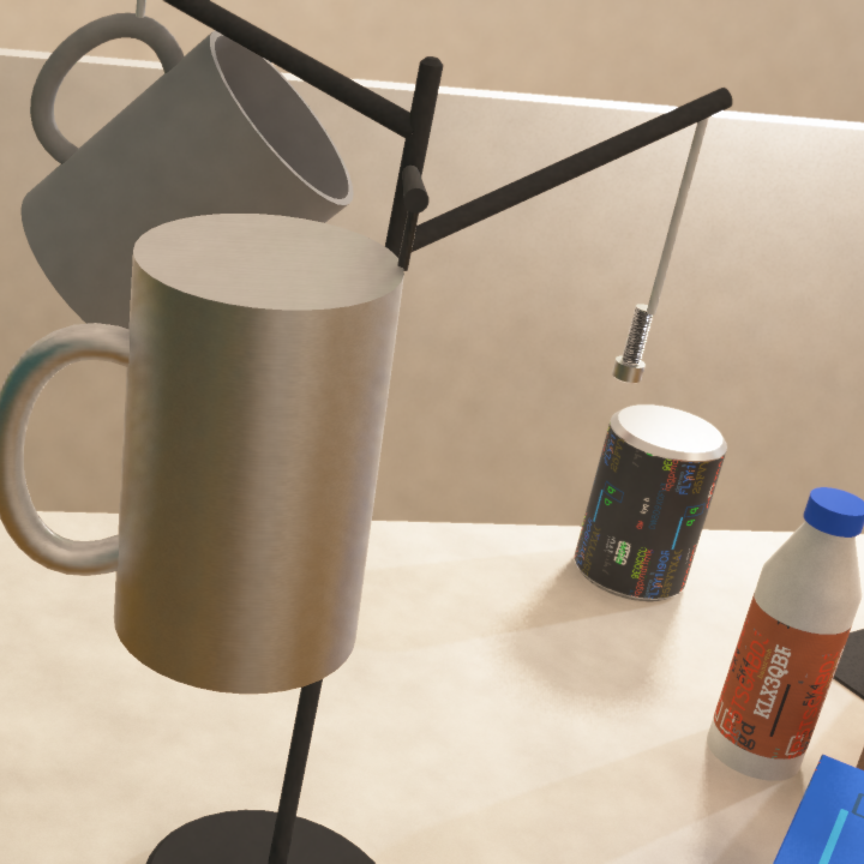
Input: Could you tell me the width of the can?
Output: 7.2cm
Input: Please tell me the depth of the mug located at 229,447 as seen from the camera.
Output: 41cm
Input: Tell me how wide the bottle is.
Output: 5.1cm
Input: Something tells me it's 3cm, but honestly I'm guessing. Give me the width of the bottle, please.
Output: 5.1cm
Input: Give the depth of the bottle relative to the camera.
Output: 86.7cm
